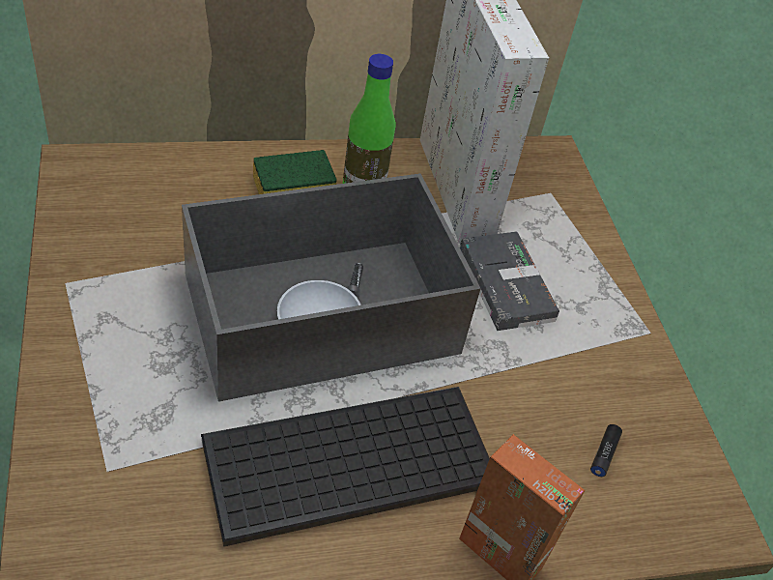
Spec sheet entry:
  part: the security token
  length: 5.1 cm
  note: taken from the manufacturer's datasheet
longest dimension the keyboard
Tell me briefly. About 30 cm.
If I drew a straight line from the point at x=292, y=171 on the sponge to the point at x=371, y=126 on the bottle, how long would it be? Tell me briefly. Close to 15.3 cm.
